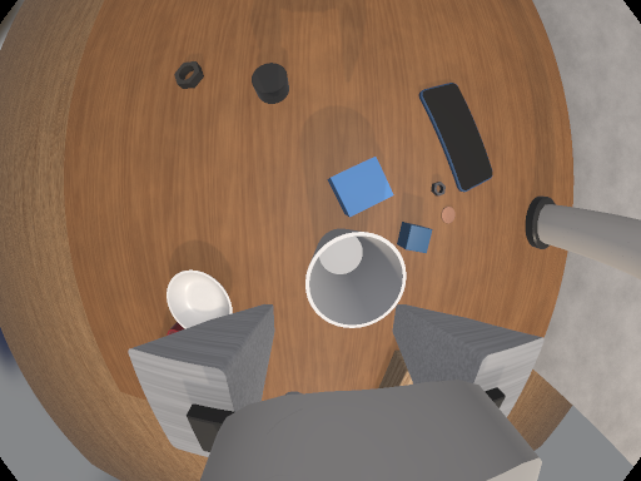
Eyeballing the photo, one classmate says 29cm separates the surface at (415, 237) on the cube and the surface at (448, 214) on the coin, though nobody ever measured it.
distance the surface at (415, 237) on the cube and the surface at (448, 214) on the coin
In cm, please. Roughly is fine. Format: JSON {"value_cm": 7}
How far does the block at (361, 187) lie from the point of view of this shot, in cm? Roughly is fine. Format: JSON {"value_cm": 23}
